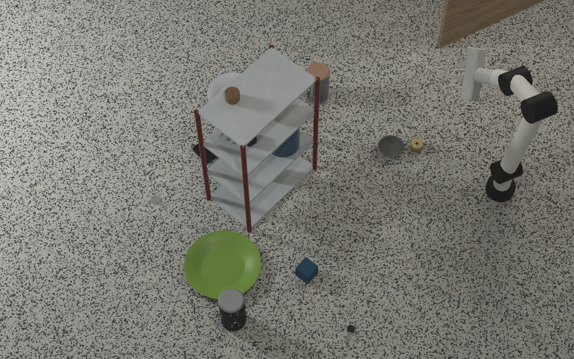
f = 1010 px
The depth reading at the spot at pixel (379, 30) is 313 centimetres.
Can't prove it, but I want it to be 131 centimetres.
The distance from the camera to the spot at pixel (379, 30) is 313 centimetres.
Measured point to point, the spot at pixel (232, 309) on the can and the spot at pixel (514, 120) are 104 centimetres apart.
